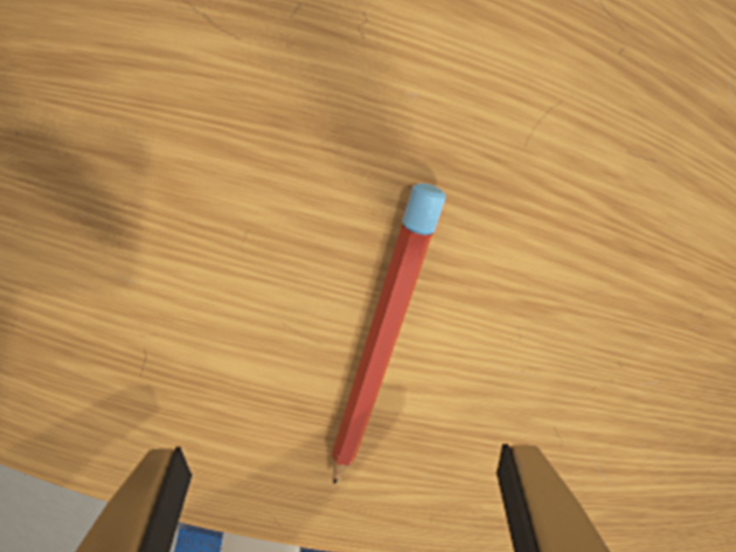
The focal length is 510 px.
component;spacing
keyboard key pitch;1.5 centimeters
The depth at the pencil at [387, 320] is 15 centimeters.
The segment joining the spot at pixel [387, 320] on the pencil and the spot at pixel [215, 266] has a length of 5 centimeters.
